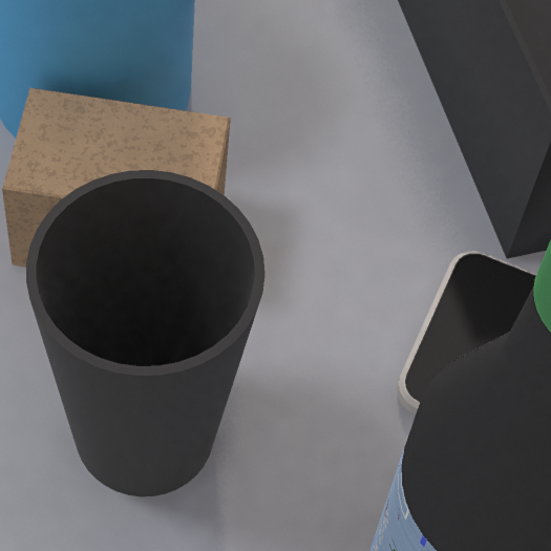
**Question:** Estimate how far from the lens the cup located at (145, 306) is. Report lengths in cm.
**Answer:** Around 54.3 centimetres.

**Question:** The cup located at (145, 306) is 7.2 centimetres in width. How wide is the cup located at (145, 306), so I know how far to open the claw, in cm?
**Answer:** 7.2 centimetres.

